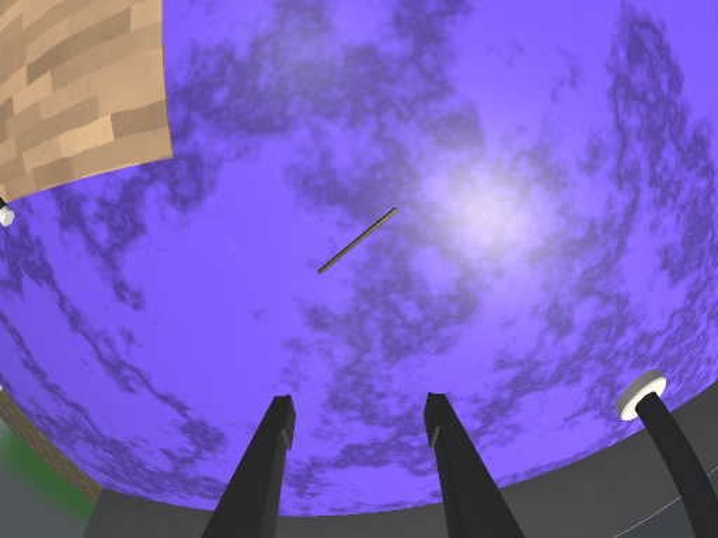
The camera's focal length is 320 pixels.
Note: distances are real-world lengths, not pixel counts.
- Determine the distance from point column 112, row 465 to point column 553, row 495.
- Going straight from point column 112, row 465 to point column 553, row 495 covers 82.1cm.
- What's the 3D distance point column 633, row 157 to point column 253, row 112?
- Measured in 3D, the distance from point column 633, row 157 to point column 253, row 112 is 28.6cm.
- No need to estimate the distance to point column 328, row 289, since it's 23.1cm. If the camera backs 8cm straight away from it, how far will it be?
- That would be 31.1cm.
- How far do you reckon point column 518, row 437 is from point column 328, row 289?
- The segment joining point column 518, row 437 and point column 328, row 289 has a length of 32.2cm.
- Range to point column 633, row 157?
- The camera sees point column 633, row 157 at a depth of 18cm.
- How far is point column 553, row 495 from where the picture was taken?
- The range from the camera to point column 553, row 495 is 37.5cm.
